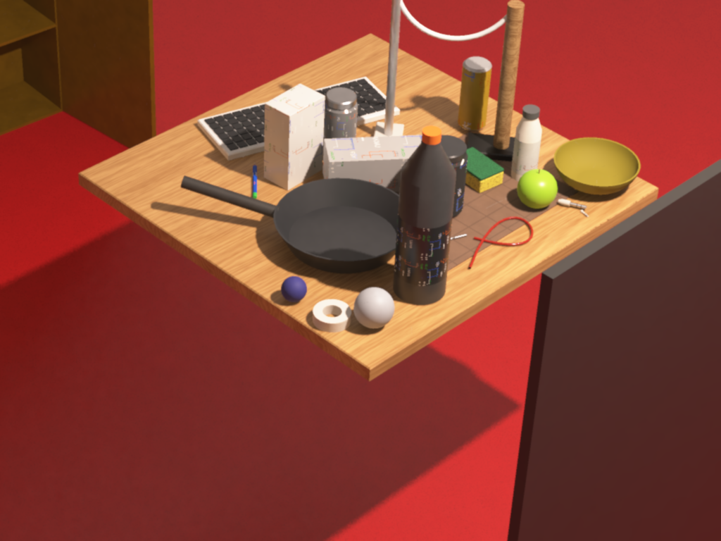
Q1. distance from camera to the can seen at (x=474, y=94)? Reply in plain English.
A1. The z-distance from the camera to the can seen at (x=474, y=94) is 3.4 m.

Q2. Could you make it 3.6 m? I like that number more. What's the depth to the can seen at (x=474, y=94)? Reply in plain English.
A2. The can seen at (x=474, y=94) is at a depth of 3.4 m.

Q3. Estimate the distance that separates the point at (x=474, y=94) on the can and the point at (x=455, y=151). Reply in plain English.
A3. Between the point at (x=474, y=94) on the can and the point at (x=455, y=151), the distance is 0.3 m.

